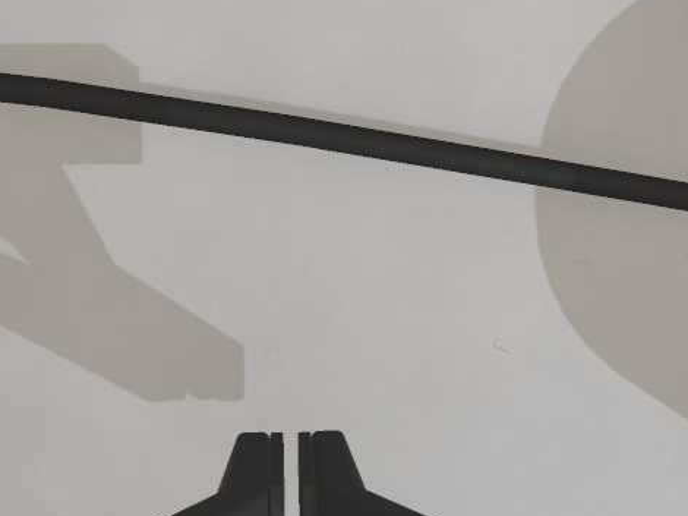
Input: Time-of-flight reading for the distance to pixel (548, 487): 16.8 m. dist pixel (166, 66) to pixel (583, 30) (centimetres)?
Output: 7.6 centimetres.
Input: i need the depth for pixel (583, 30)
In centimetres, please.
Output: 15.2 centimetres.
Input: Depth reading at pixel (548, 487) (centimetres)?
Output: That 16.8 m doesn't fit this picture. I'd estimate 16.8 centimetres.
